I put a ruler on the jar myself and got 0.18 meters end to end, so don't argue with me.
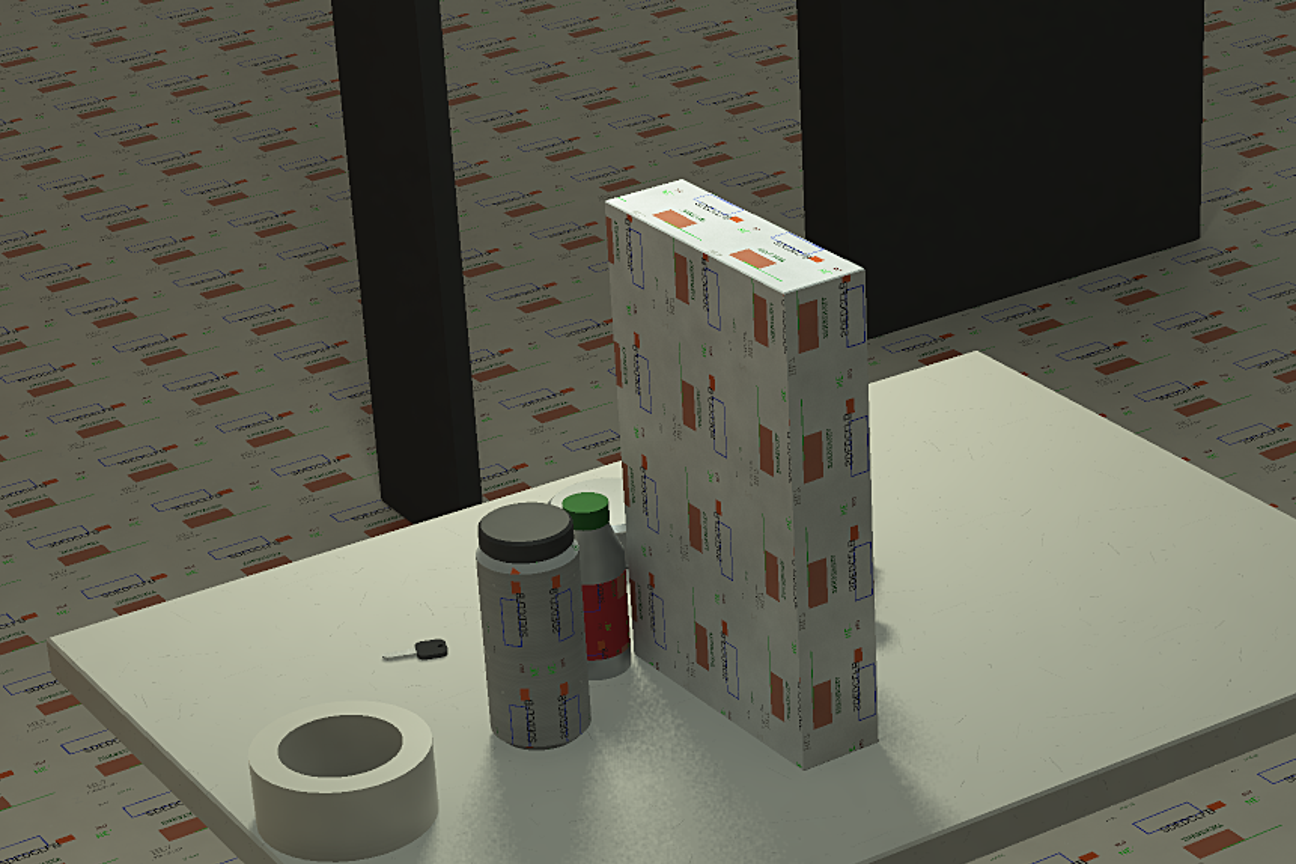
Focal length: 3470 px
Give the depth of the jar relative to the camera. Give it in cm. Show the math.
Physical size: about 18.0 cm (as stated)
Endpoints: (523, 502), (542, 749)
Size in pixels = sqrt((542 - 523)^2 + (749 - 502)^2) = 248 px
Distance from the camera = focal length * physical size / size in pixels = 3470 * 18.0 / 248 = 251.9 cm
